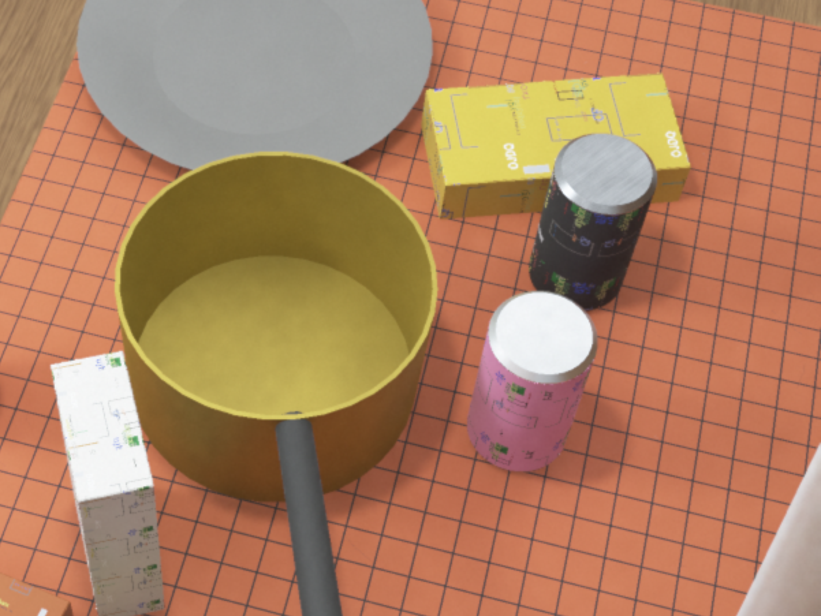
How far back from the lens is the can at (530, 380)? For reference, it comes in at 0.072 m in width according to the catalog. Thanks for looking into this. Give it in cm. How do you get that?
True size = 7.2 cm (your figure)
Edge pixels: (480, 364), (579, 397)
Size in the image = sqrt((579 - 480)^2 + (397 - 364)^2) = 104 px
Focal length ≈ 1690 px
Depth = focal length * true size / size in the image = 1690 * 7.2 / 104 = 117.0 cm
